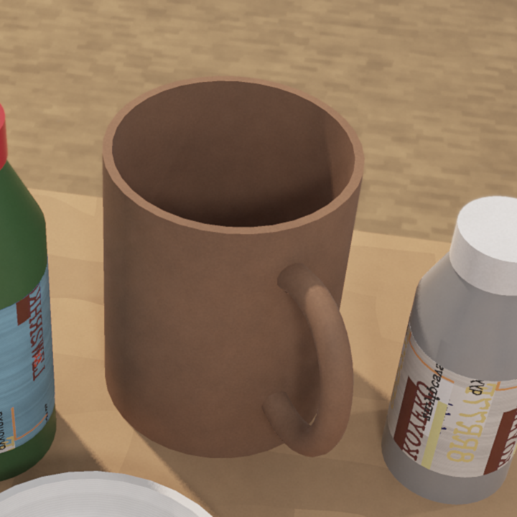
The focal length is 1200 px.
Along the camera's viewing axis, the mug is 0.36 m out.
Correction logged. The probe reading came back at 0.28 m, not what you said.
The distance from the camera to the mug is 0.28 m.
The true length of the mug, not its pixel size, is 0.1 m.
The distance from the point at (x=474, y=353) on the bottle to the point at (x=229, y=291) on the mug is 0.06 m.
